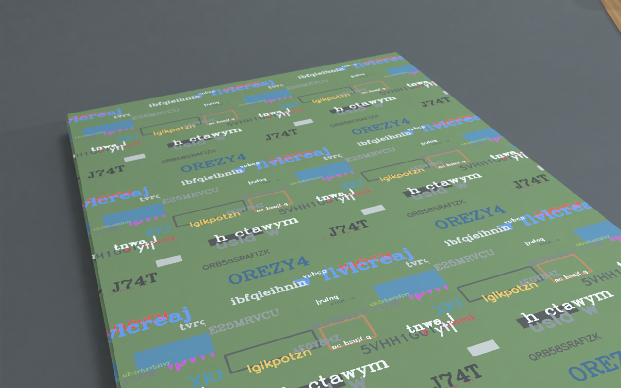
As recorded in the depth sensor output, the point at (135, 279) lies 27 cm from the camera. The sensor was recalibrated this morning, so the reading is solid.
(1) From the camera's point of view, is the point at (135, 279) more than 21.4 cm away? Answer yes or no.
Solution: Yes
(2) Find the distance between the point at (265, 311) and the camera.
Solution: That's 25.2 cm.
